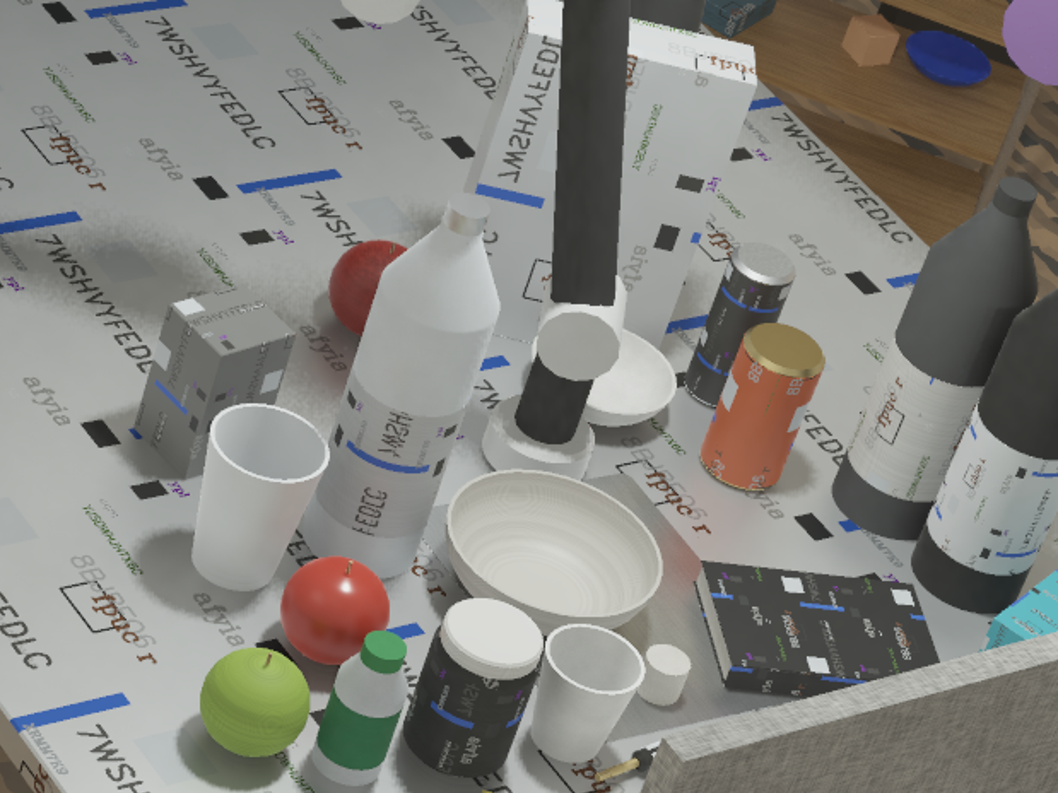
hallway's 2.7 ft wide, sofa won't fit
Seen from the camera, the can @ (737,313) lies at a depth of 11.1 ft.
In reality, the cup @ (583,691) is 0.2 ft wide.
